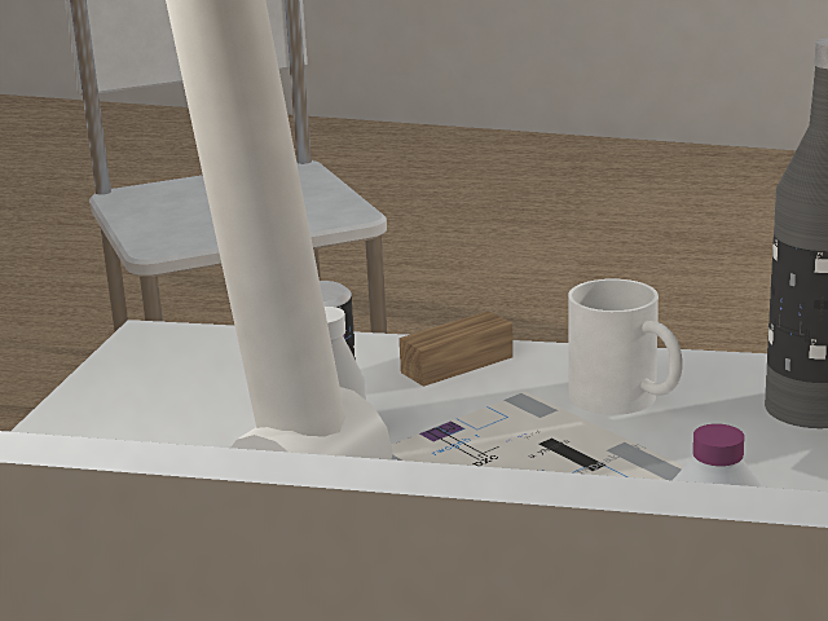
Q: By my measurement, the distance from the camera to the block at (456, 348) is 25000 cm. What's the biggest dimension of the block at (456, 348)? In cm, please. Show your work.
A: 25000 cm can't be right, so I'll go by the picture.
Depth ≈ 128.1 cm
Edges: (401, 365), (512, 331)
Apparent span = √((512 - 401)² + (365 - 331)²) = 116 px
Focal length ≈ 1450 px
Actual span = depth · apparent span / focal length = 128.1 · 116 / 1450 = 10.2 cm
